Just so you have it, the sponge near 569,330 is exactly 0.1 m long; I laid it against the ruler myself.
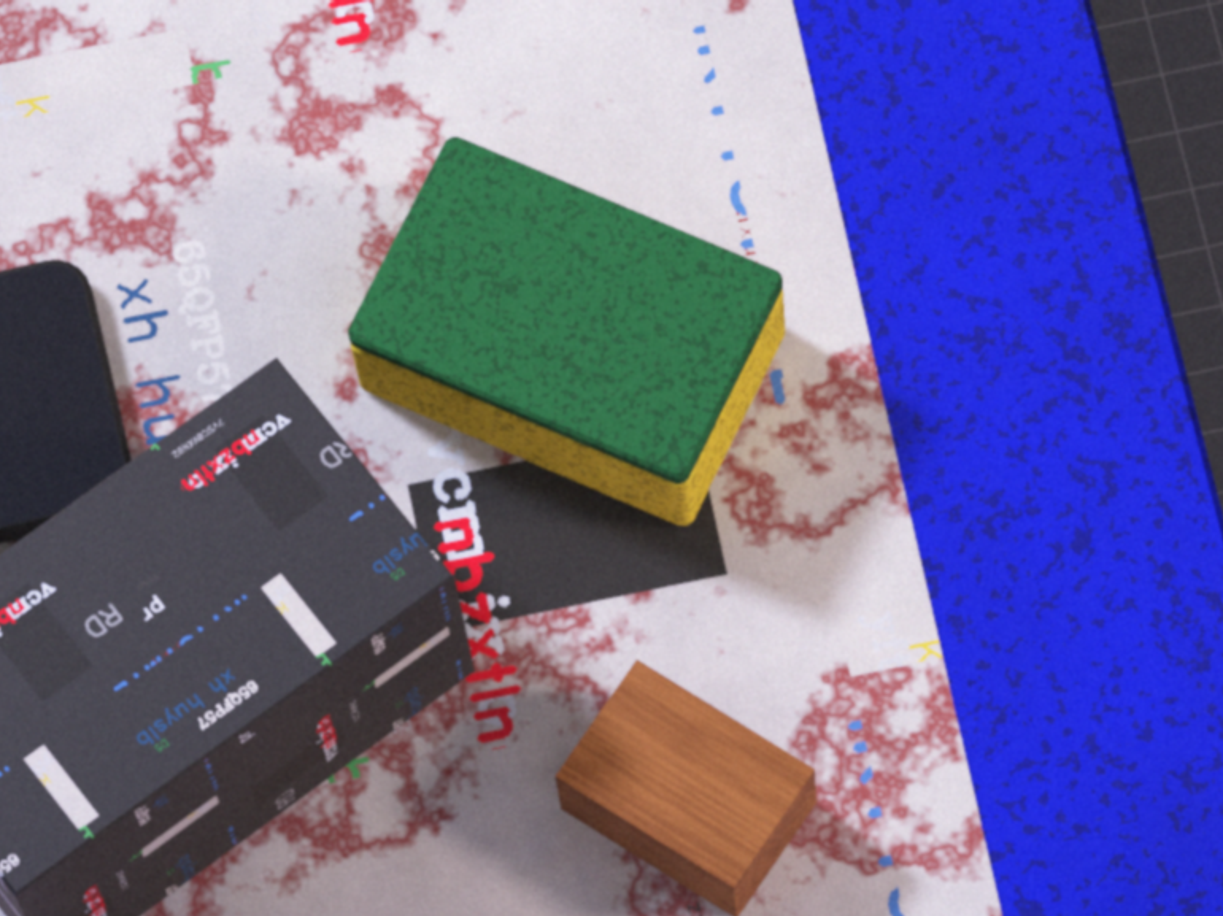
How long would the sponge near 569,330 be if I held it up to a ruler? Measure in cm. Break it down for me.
True size: about 10.0 cm (given)
So the length is 10.0 cm.
